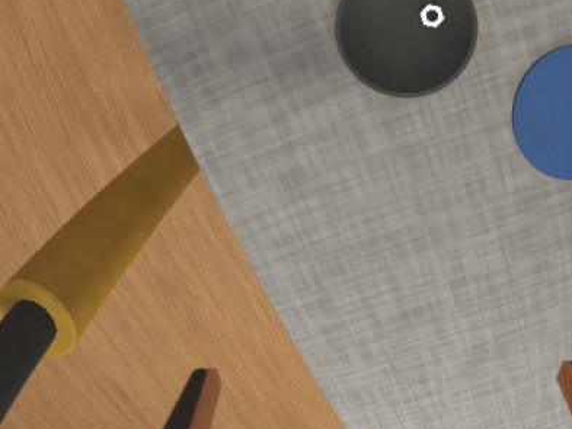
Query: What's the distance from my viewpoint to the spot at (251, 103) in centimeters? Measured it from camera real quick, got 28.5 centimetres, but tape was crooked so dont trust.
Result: 31.8
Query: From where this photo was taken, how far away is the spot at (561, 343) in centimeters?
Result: 37.8
